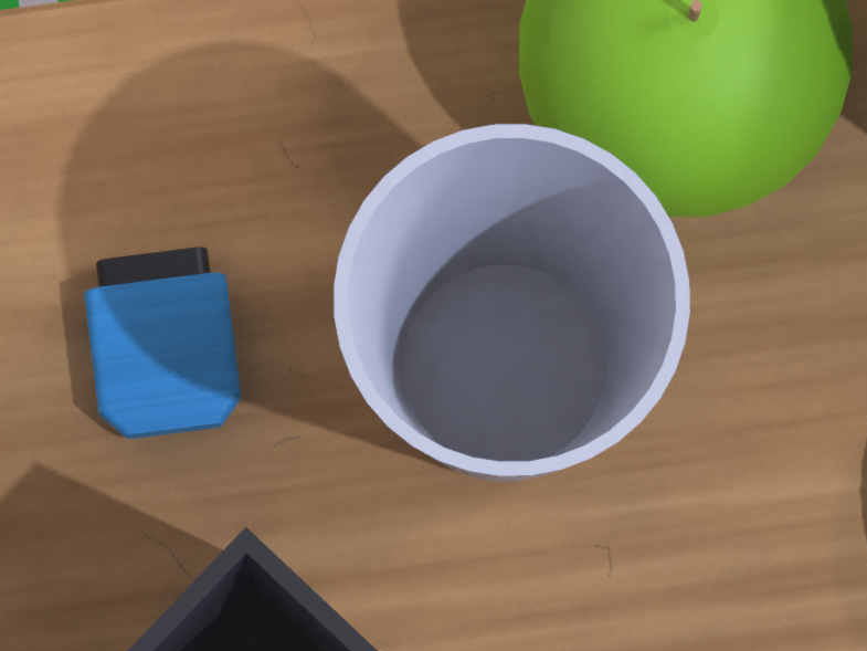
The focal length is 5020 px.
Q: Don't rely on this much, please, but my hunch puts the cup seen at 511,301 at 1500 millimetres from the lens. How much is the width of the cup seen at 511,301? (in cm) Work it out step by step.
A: Depth ≈ 106.3 cm
Edges: (373, 189), (650, 410)
Span in pixels = √((650 − 373)² + (410 − 189)²) = 354 px
Real span = depth × span in pixels ÷ focal length = 106.3 × 354 ÷ 5020 = 7.5 cm
